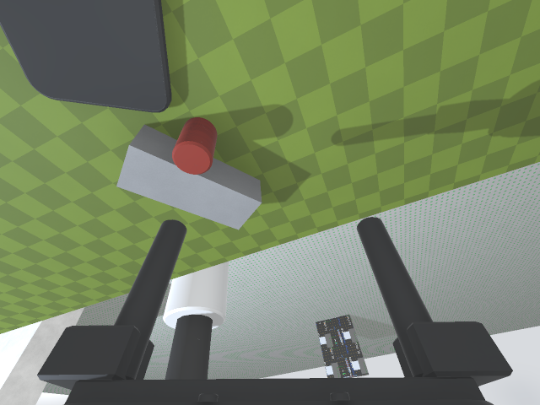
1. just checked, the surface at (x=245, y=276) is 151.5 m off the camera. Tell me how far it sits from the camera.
Roughly 151.5 centimetres. The 151.5 m figure must have the wrong number or unit.
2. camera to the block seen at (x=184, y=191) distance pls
Approximately 16 centimetres.
